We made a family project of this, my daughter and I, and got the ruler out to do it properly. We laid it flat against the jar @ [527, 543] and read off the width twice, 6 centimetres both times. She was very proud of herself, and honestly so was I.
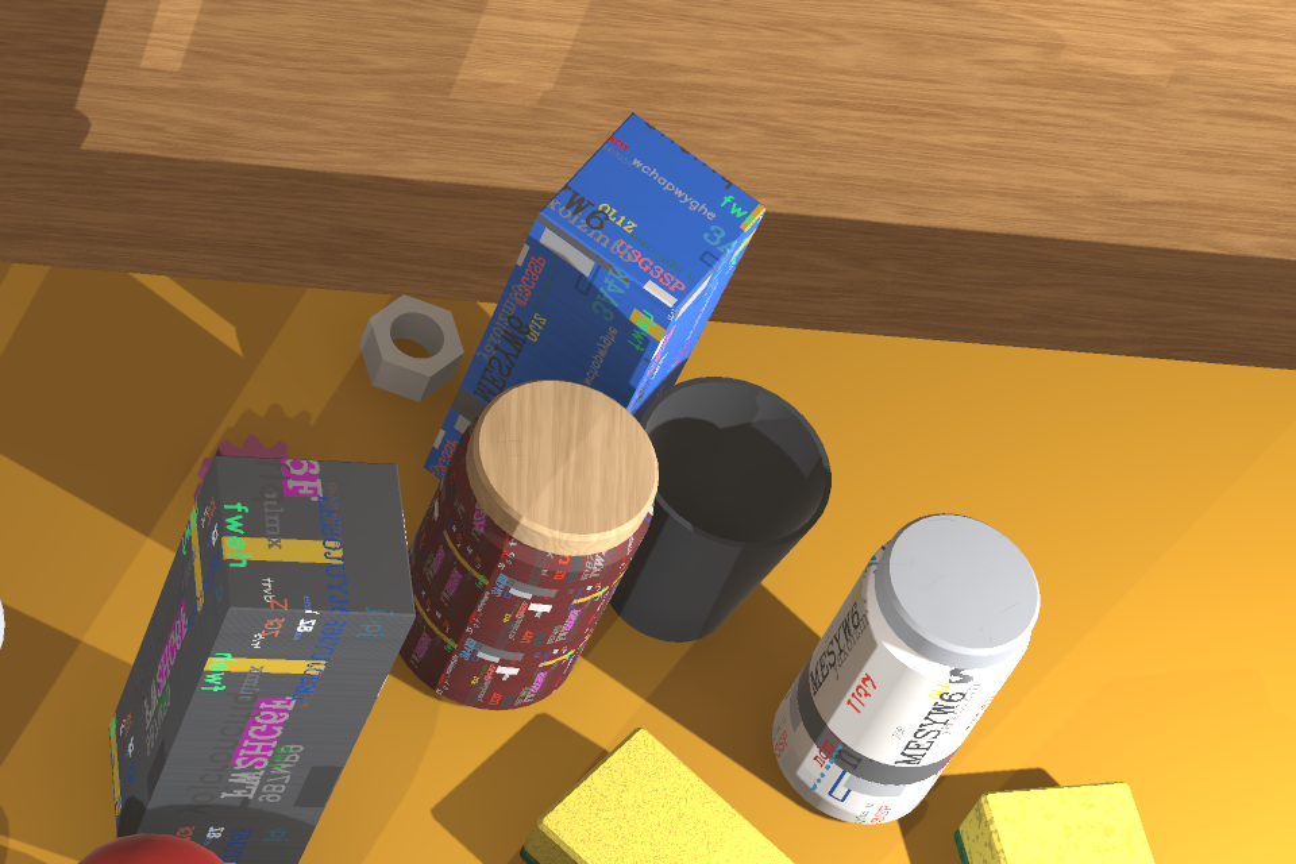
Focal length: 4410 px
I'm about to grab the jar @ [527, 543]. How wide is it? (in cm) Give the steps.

True size ≈ 6.0 cm (your figure)
So the width is 6.0 cm.
